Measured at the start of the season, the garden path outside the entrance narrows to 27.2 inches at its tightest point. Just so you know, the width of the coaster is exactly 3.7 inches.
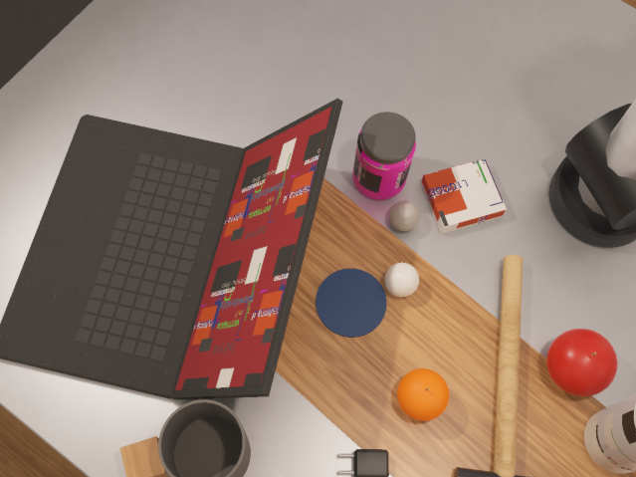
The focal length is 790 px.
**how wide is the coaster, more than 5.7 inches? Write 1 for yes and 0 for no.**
0

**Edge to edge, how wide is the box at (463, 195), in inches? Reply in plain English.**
3.8 inches

